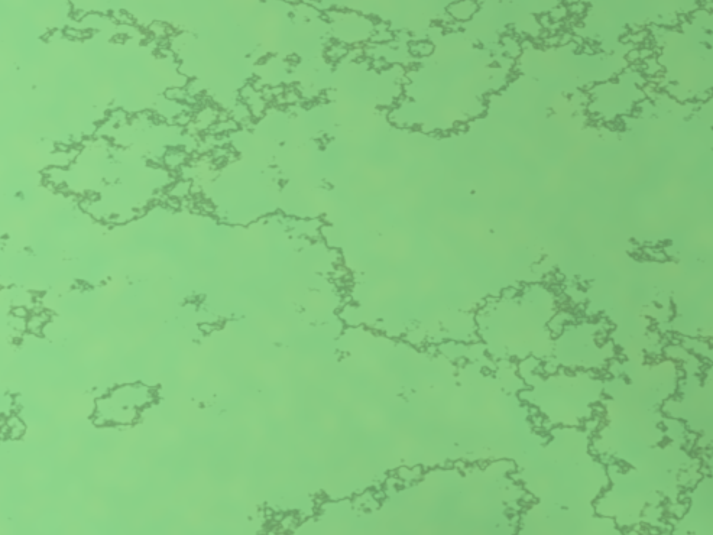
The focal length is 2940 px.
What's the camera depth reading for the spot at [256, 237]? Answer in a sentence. The depth is 2.57 metres.
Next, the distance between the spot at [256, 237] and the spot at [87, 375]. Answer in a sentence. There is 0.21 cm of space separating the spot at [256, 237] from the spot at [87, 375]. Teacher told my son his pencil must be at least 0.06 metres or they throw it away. I think there's been a mix-up: it looks like 0.21 metres, not 0.21 cm.
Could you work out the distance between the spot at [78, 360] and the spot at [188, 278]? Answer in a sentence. They're about 0.13 metres apart.
